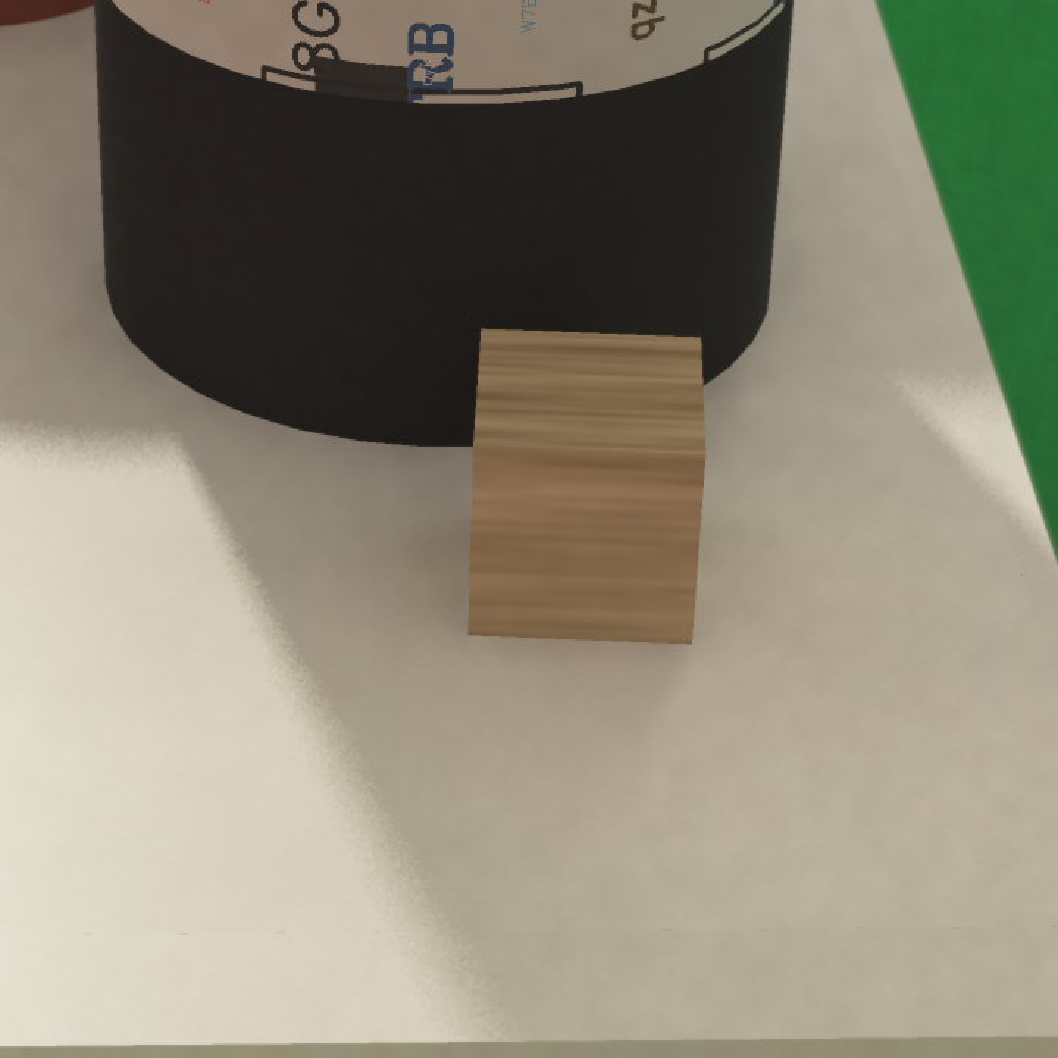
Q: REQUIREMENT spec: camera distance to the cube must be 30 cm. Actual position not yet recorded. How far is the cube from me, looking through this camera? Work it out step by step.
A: True size ≈ 2.2 cm
Edge pixels: (472, 481), (702, 490)
Size in pixels = √((702 − 472)² + (490 − 481)²) = 230 px
Focal length ≈ 3380 px
Depth = focal length × true size / size in pixels = 3380 × 2.2 / 230 = 32.3 cm
